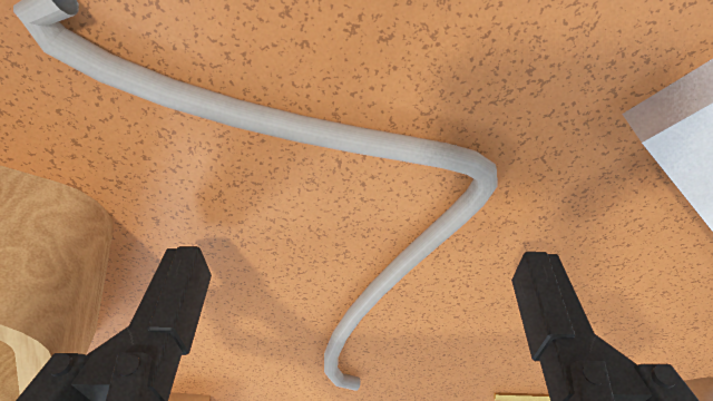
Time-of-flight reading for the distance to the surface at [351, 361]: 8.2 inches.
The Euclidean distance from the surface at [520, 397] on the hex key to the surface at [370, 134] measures 7.7 inches.
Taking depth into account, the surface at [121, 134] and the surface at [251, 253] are 2.2 inches apart.
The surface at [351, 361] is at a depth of 8.2 inches.
